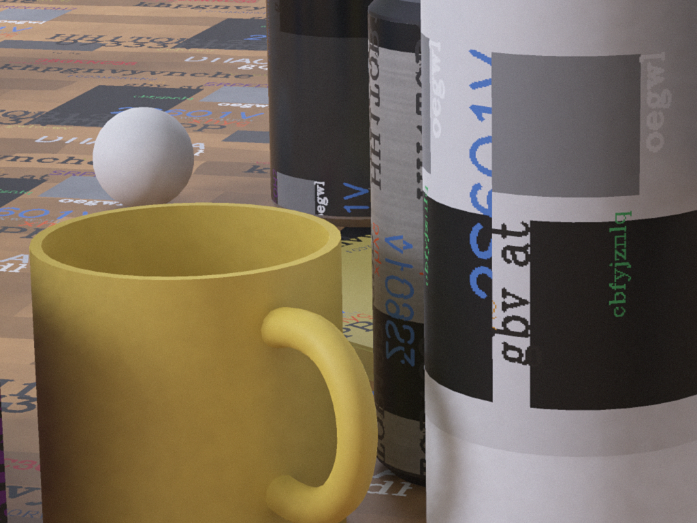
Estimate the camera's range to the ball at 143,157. approximately 1.032 meters
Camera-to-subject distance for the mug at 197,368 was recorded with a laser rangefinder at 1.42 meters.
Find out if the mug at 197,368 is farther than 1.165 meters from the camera yes
